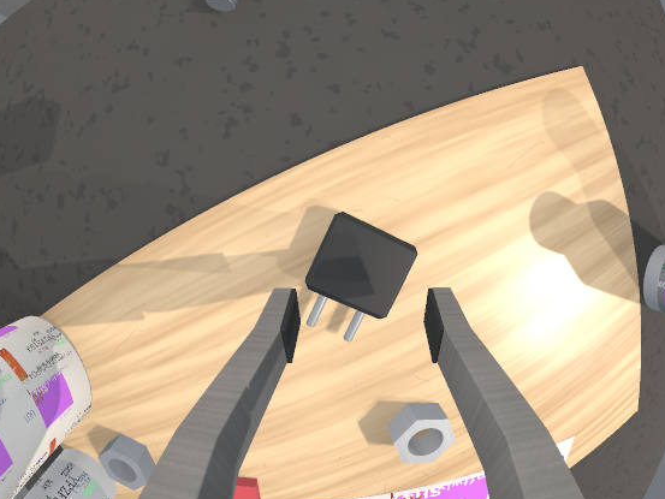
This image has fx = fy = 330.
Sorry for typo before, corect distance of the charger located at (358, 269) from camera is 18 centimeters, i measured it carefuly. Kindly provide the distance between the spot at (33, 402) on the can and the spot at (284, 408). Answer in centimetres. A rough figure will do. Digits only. 17
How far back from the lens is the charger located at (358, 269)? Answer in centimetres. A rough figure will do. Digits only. 18
